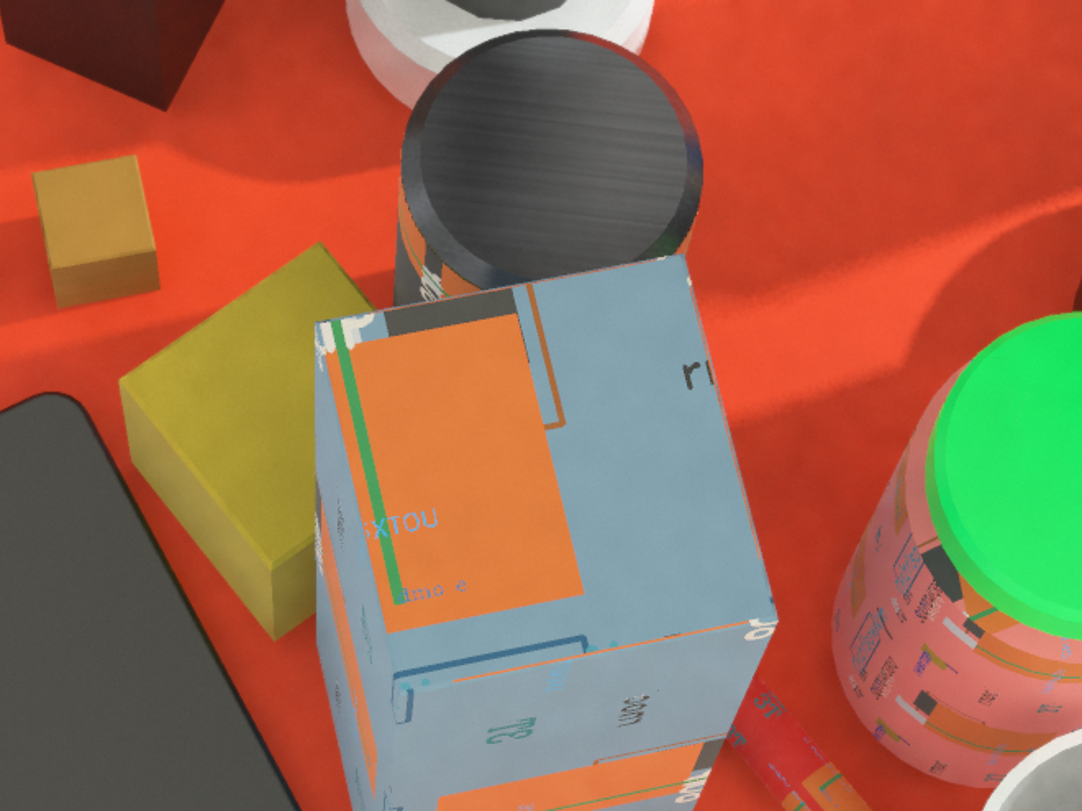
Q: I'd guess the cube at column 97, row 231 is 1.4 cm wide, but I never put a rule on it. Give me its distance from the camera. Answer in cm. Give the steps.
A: Real size ~ 2.6 cm
Edge pixels: (44, 241), (148, 220)
Apparent size = sqrt((148 - 44)**2 + (241 - 220)**2) = 106 px
Focal length ~ 3300 px
Distance from the camera = focal length * real size / apparent size = 3300 * 2.6 / 106 = 80.9 cm
